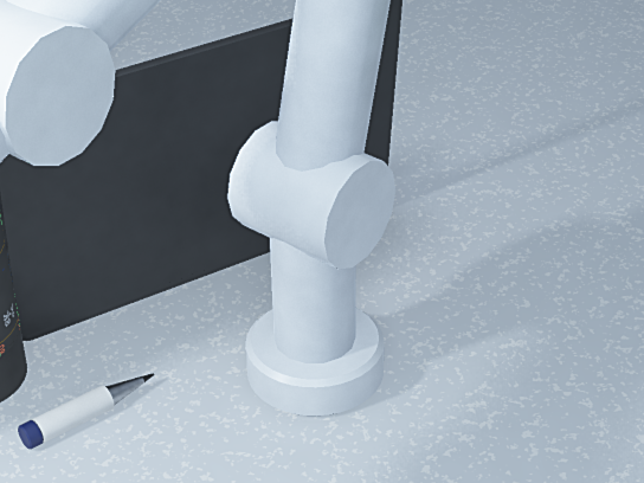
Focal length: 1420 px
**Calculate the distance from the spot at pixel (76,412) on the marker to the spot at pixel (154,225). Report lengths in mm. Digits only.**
168

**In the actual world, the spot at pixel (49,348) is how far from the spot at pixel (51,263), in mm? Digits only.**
72

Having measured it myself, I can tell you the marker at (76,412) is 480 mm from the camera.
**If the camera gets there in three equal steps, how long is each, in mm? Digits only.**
160

